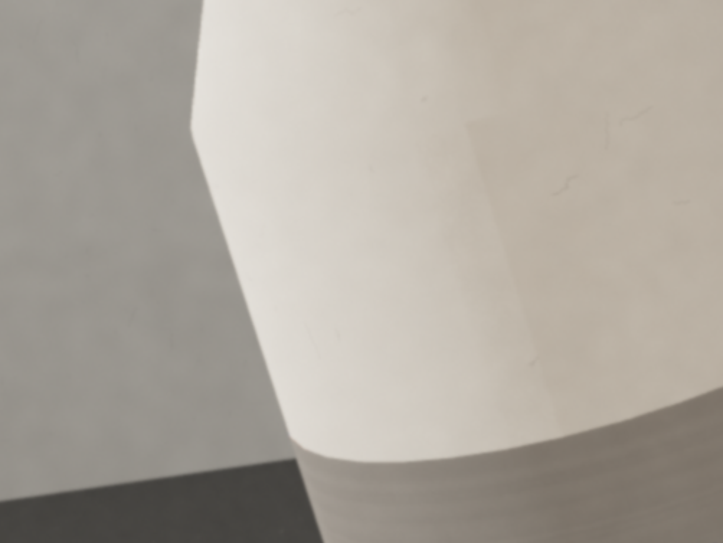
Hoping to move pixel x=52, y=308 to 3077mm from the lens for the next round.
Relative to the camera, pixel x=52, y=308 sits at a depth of 3422mm.
